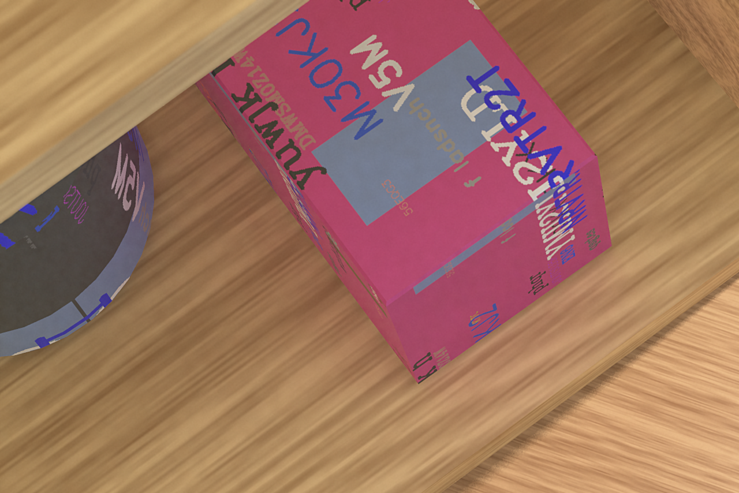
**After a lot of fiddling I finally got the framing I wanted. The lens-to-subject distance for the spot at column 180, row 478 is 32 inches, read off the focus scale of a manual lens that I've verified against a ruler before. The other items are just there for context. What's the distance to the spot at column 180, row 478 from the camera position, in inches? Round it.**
32 inches.

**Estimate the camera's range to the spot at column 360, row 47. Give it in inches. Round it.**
Roughly 30 inches.

